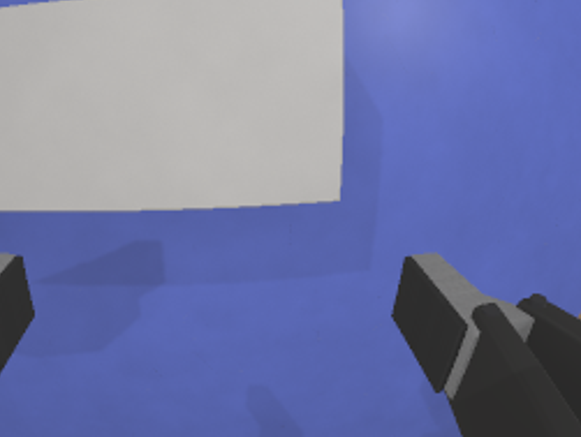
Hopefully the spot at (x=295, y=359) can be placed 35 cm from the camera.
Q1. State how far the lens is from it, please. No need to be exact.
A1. 27 cm

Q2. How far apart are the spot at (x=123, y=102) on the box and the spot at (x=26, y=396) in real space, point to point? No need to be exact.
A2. 24 cm

